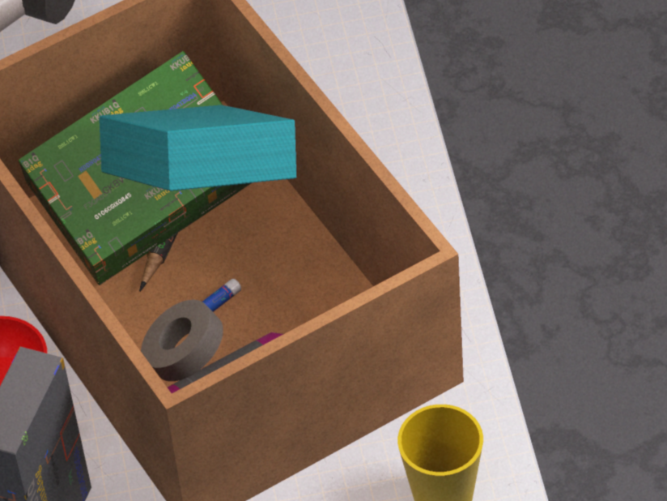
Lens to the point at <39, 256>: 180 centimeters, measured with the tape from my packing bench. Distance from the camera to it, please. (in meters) 1.8 m.
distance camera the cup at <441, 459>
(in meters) 1.79 m.
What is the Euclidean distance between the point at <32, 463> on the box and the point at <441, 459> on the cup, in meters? 0.25 m.
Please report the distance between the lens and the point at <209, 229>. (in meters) 1.93 m.
